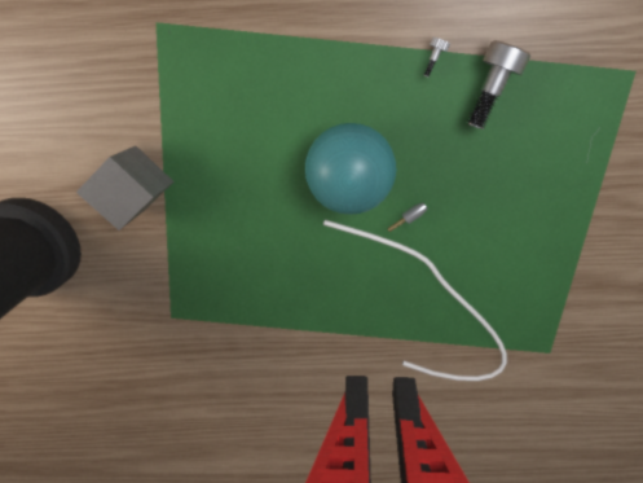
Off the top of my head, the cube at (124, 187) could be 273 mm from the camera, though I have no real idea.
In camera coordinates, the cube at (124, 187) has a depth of 350 mm.
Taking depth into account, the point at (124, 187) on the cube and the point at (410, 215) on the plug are 227 mm apart.
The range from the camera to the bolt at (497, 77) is 313 mm.
